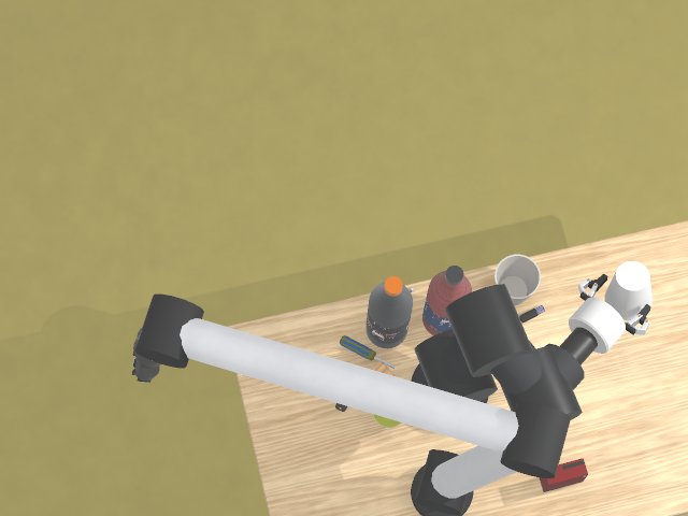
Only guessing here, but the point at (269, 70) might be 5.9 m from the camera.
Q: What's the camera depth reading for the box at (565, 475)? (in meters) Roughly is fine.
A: 3.7 m.
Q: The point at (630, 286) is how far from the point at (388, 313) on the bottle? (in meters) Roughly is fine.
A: 0.4 m.
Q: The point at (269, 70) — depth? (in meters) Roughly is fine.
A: 4.8 m.
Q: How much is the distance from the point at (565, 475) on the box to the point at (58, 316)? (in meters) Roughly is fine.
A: 1.4 m.
